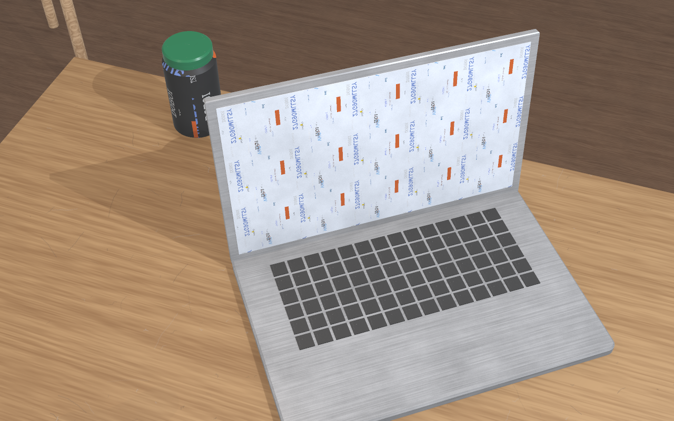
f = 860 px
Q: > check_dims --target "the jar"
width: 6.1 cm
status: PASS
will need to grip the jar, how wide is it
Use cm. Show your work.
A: True size = 6.1 cm (as stated)
Answer: 6.1 cm
